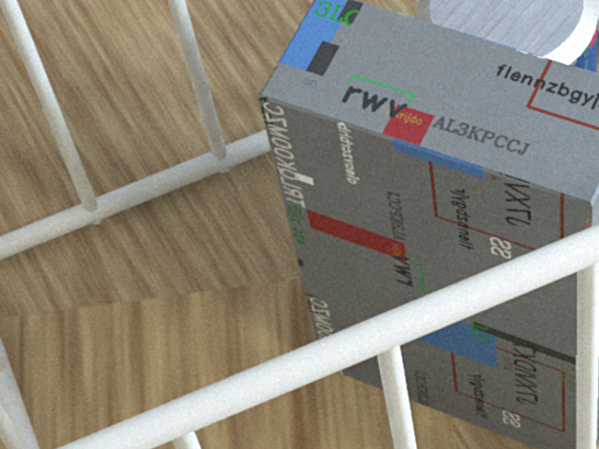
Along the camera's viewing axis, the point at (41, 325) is 66.6 centimetres out.
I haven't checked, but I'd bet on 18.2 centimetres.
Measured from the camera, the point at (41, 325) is 66.6 centimetres away.
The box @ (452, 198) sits 50.5 centimetres from the camera.
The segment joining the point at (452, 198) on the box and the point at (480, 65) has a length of 3.7 centimetres.
